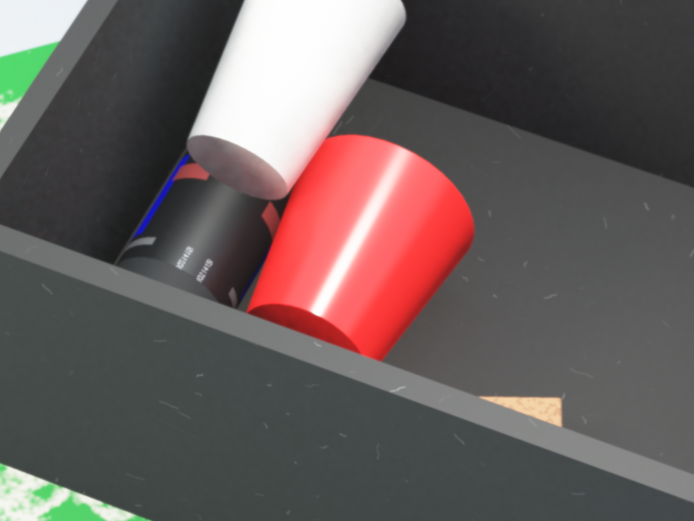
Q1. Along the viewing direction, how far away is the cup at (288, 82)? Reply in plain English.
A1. The cup at (288, 82) is at a depth of 1.53 meters.

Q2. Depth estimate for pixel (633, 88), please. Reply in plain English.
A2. The depth of pixel (633, 88) is 1.61 meters.

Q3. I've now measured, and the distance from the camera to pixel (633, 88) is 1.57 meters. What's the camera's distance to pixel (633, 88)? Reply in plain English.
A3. Along the camera's viewing axis, pixel (633, 88) is 1.57 meters out.

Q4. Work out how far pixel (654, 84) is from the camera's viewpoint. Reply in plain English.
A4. Relative to the camera, pixel (654, 84) sits at a depth of 1.56 meters.

